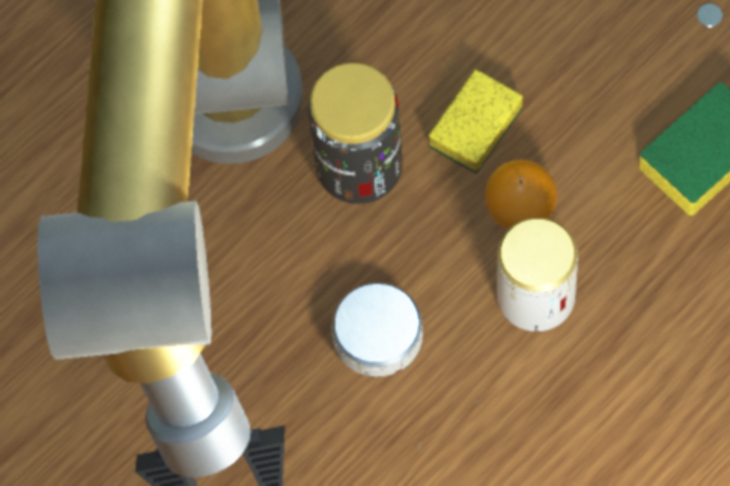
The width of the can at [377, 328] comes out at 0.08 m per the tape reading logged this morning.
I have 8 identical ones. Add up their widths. Going by the figure you gave, it's 0.64 m.
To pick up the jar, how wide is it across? 0.08 m wide.
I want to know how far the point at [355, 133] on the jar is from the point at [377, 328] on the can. 0.18 m
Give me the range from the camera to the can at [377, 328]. 2.51 m.
